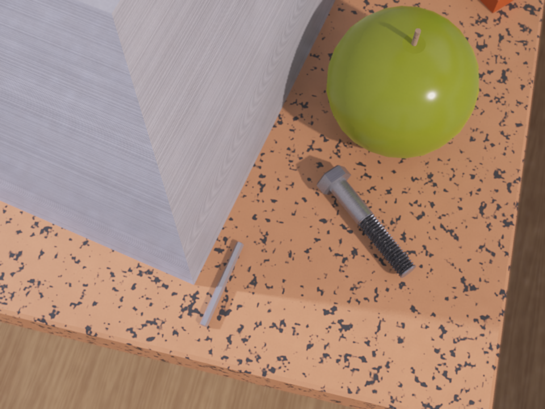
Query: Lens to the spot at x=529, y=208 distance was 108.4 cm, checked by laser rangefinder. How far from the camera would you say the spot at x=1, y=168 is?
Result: 33.9 cm
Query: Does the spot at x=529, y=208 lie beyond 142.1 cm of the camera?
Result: no
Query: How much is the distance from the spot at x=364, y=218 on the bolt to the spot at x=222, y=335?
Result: 9 cm
